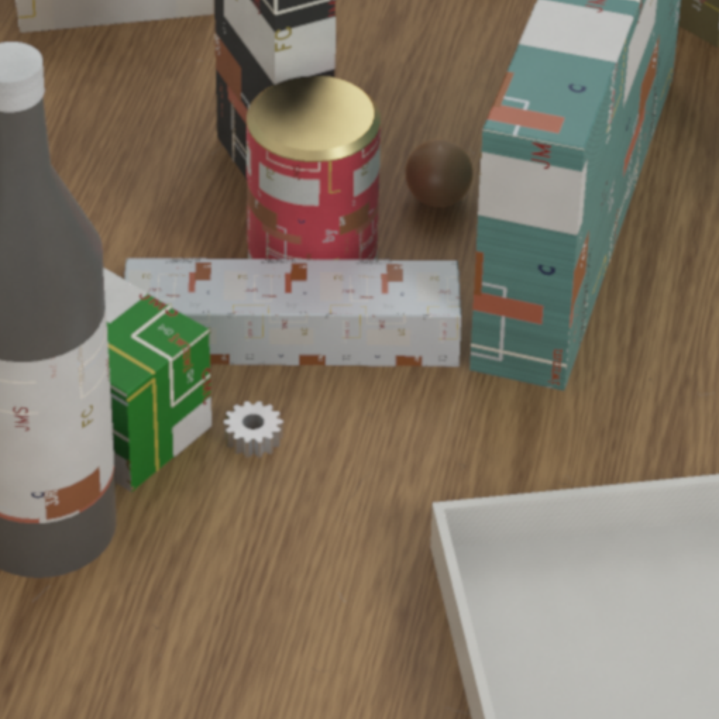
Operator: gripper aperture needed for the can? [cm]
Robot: 7 cm
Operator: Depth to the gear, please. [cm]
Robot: 152 cm
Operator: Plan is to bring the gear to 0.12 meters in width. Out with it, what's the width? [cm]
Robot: 3 cm
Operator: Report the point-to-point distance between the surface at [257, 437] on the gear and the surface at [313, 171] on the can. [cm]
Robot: 15 cm
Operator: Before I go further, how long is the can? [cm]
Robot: 10 cm
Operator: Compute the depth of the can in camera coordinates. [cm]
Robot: 155 cm
